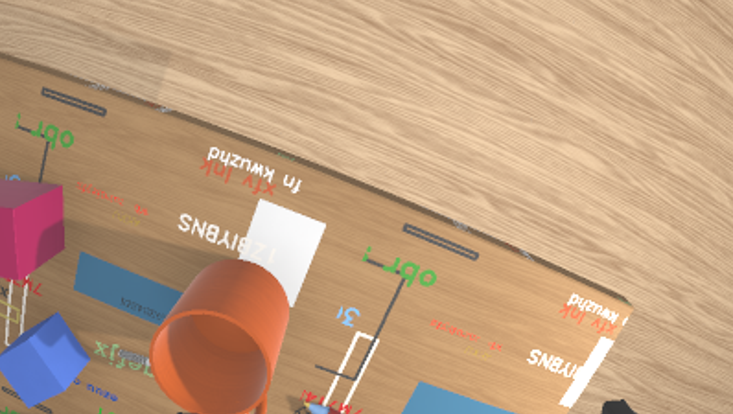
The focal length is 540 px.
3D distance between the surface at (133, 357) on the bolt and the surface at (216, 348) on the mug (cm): 8.3
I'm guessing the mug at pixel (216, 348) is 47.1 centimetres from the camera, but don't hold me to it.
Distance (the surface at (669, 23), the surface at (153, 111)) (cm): 127.8
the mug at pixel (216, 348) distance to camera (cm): 44.8
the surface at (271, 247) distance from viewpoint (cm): 43.4
